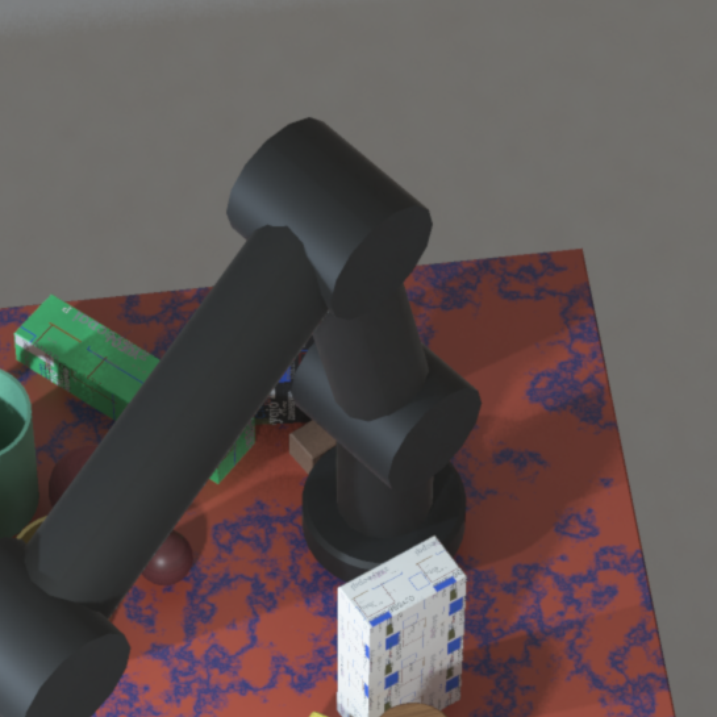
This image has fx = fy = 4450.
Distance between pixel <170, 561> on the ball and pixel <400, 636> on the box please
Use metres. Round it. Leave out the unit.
0.2
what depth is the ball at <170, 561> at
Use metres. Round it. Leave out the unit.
3.3
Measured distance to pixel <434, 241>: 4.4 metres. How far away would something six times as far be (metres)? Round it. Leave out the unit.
26.4
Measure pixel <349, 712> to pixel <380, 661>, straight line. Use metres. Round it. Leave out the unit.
0.1
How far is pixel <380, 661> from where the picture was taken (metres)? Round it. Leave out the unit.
3.2
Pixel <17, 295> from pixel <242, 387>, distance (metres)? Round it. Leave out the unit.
1.4
